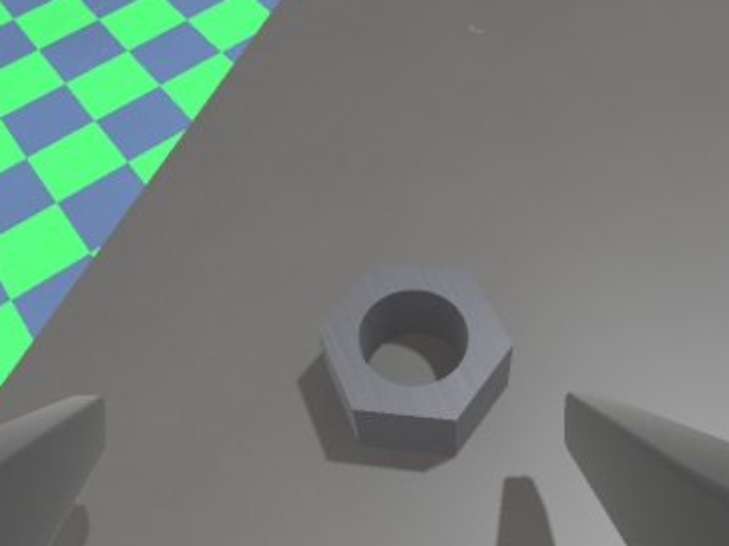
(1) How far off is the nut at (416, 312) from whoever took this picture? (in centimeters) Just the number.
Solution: 19.5
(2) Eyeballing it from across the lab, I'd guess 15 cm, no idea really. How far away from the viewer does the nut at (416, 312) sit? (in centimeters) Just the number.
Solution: 19.5
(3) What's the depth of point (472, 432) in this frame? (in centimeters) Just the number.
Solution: 18.7
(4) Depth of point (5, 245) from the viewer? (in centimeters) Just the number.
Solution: 23.3
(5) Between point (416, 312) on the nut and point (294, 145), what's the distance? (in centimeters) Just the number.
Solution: 7.9
